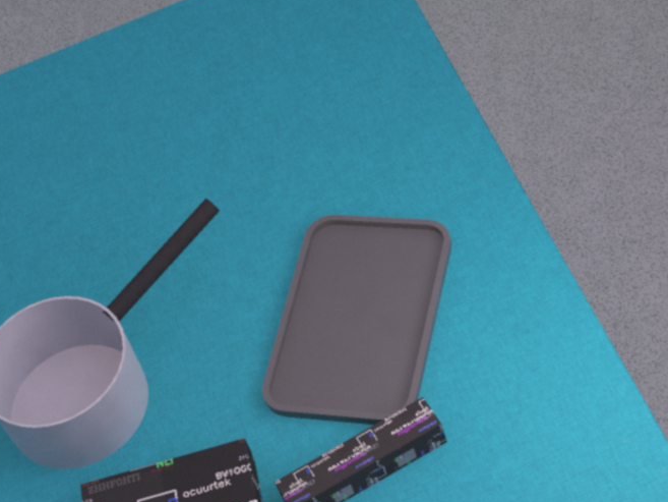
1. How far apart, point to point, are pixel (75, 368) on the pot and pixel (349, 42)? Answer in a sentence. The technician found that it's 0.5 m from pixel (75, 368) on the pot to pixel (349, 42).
That's given as 0.5 m.
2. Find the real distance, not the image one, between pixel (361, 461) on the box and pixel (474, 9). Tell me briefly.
Straight line: 1.37 m.
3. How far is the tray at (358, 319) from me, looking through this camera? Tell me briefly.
1.74 m.
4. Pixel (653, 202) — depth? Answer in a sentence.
It's 2.52 m away.
